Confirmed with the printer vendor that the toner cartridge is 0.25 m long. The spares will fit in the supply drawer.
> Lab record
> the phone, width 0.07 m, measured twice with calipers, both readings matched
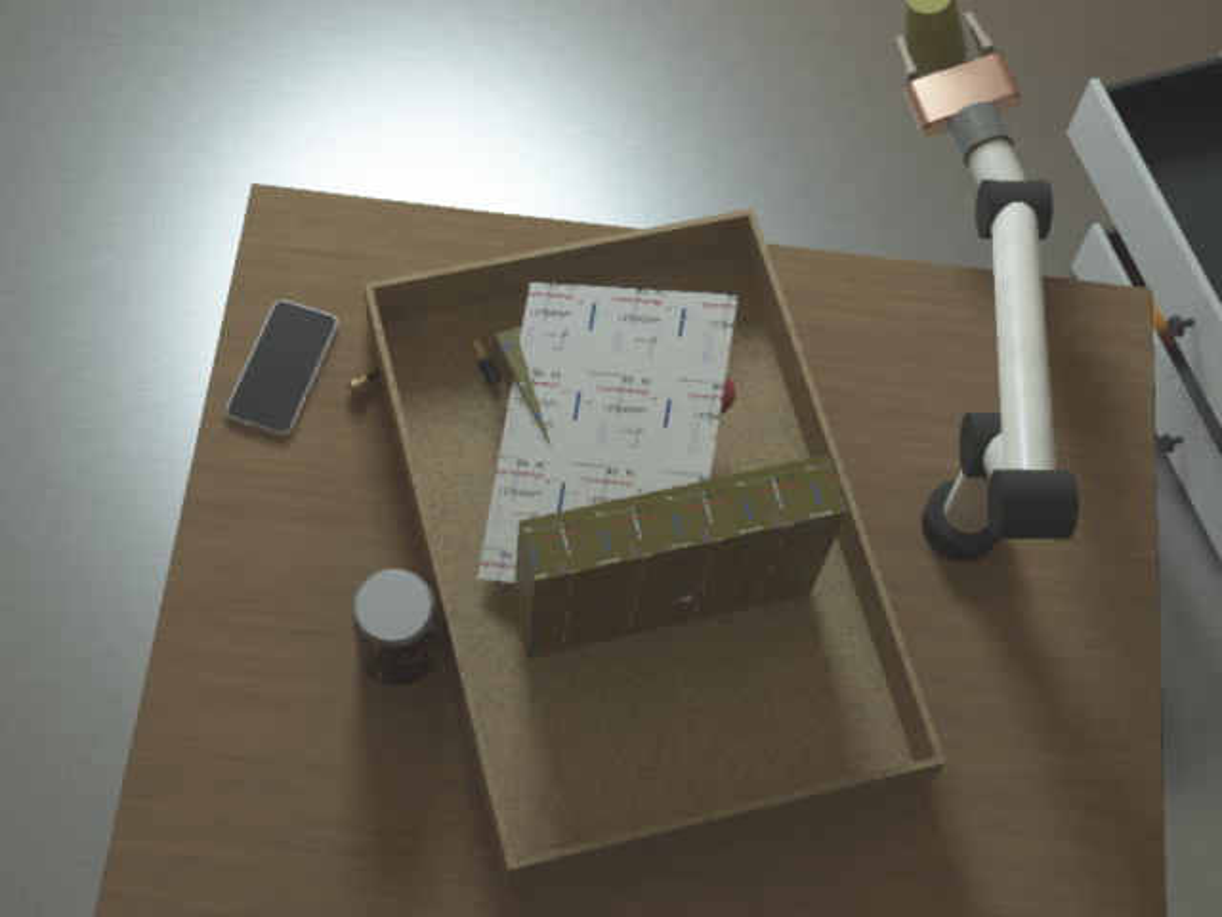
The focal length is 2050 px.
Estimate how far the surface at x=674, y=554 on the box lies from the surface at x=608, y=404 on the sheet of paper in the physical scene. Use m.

0.23 m

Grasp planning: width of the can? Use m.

0.07 m

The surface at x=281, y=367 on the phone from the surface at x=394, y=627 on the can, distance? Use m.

0.35 m

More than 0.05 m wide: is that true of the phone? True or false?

true

